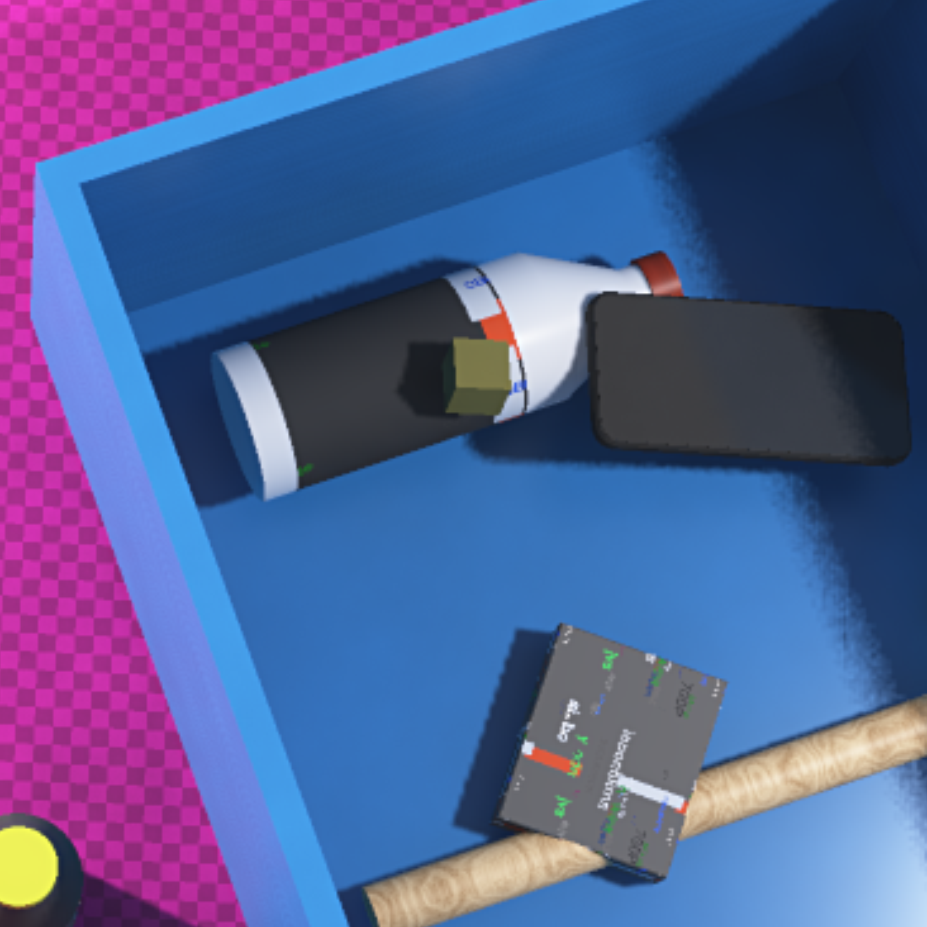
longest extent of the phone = 14 centimeters.
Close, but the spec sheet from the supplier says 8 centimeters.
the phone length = 8 centimeters.
